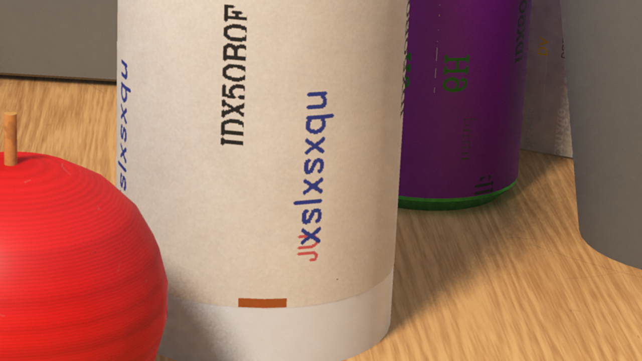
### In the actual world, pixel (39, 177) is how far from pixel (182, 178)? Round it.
5 centimetres

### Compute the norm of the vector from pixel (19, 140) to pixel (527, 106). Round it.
15 centimetres

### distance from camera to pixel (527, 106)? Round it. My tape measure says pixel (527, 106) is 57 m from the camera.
57 m can't be right. It looks like about 57 centimetres.

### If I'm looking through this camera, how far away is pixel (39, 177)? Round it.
37 centimetres

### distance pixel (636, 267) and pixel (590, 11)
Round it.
7 centimetres

